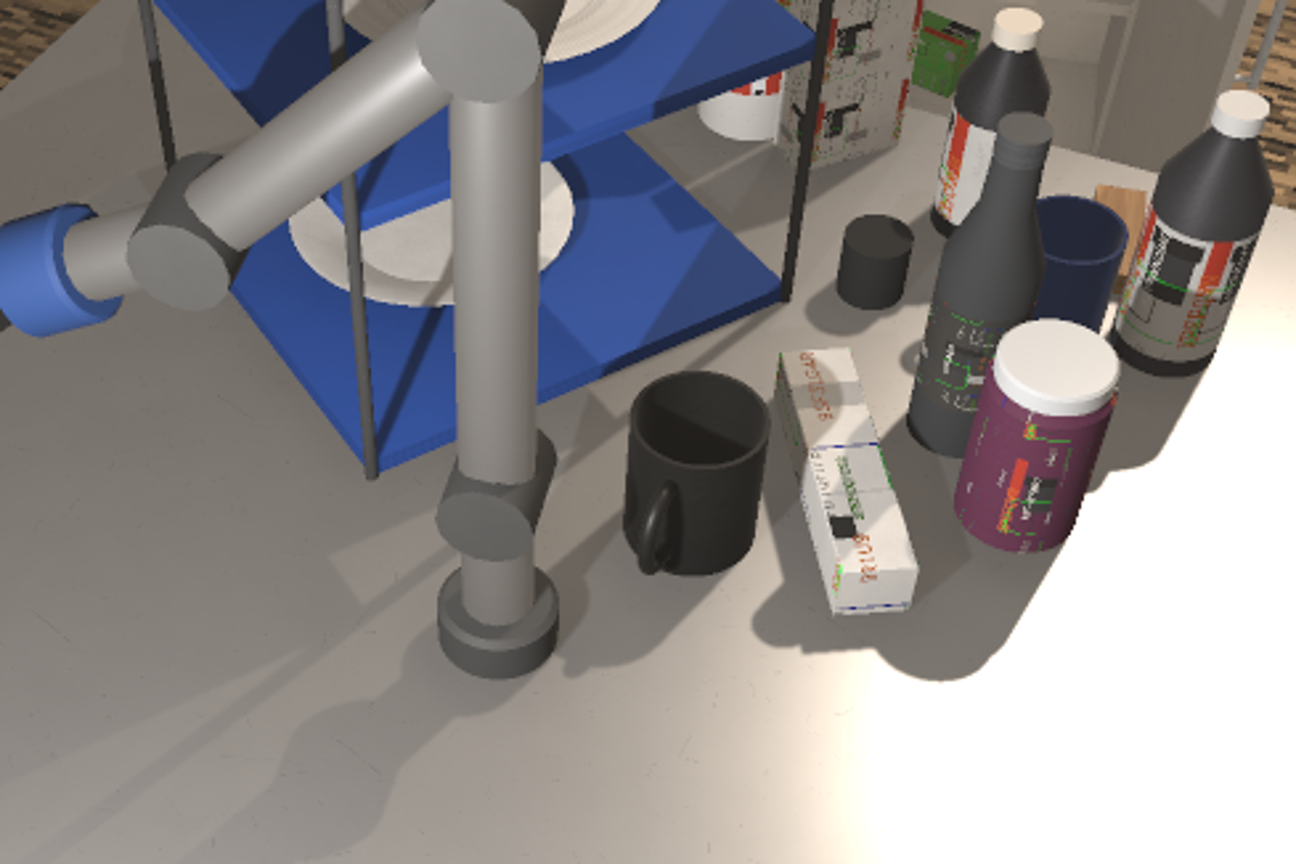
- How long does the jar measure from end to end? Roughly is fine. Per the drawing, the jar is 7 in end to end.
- Using the given value, 7 in.
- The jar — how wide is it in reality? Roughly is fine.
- 4 in wide.
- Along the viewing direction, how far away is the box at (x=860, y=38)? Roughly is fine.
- 67 in from the camera.
